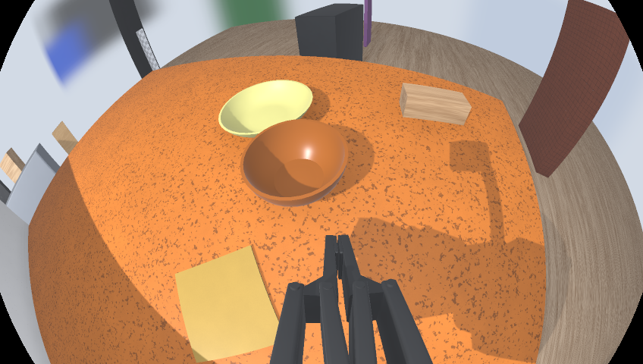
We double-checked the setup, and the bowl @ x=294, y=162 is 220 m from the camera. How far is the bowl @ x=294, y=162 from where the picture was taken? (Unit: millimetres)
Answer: I think there's been a mix-up: it looks like 221 millimetres, not 220 m.
